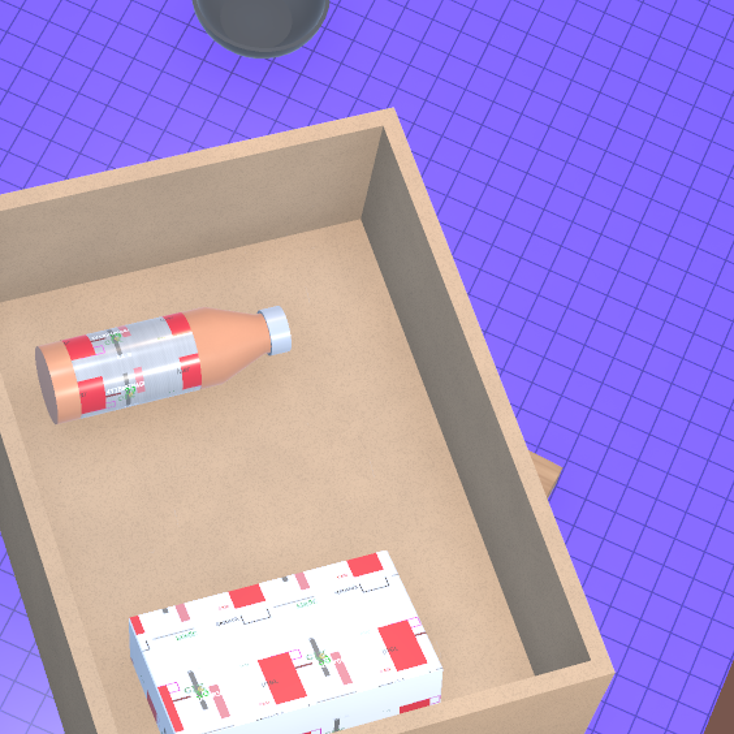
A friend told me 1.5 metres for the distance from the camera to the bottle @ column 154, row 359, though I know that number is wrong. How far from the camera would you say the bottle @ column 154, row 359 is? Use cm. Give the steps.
Physical span ≈ 5.0 cm
Edge pixels: (155, 317), (173, 395)
Apparent span = √((173 − 155)² + (395 − 317)²) = 80 px
Focal length ≈ 3210 px
Depth = focal length × physical span ÷ apparent span = 3210 × 5.0 ÷ 80 = 200.6 cm
